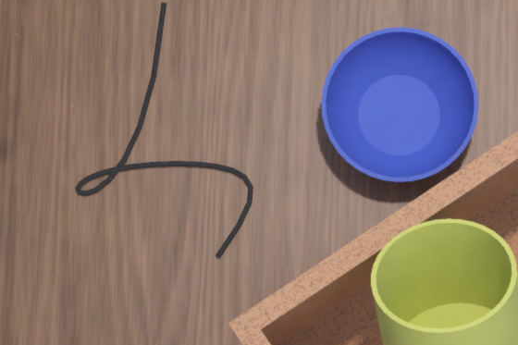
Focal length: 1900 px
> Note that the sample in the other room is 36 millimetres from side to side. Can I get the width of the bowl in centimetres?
10.5 cm.
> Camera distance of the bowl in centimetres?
132.1 cm.
